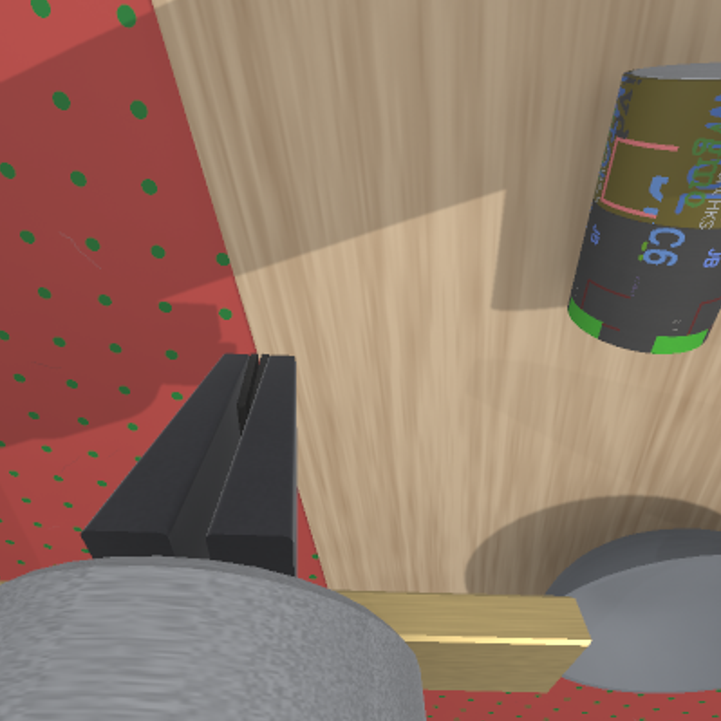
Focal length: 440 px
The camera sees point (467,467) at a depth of 19.3 centimetres.
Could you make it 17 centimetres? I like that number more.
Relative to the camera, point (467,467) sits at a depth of 19.3 centimetres.
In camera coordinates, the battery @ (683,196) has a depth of 9 centimetres.
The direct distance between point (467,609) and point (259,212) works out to 10.7 centimetres.
